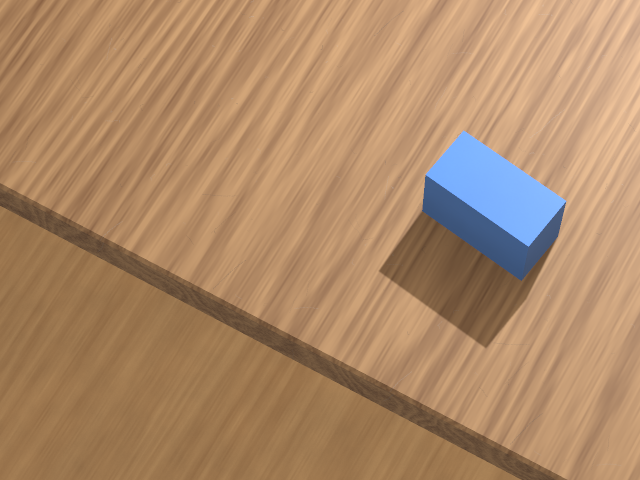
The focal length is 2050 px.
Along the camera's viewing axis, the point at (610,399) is 104.1 centimetres out.
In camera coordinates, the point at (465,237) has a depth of 107.4 centimetres.
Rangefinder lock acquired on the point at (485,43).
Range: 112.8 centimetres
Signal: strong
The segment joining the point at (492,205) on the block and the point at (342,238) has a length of 8.7 centimetres.
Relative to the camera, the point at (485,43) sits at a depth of 112.8 centimetres.
